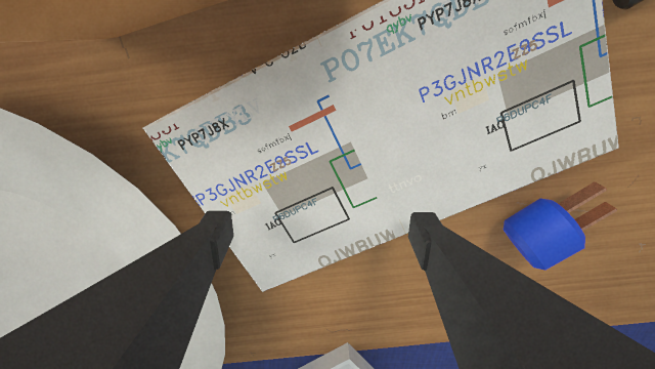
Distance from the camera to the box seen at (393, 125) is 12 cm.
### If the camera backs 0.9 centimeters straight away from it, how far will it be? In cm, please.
12.9 centimeters.

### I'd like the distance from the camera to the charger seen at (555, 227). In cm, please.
14 centimeters.

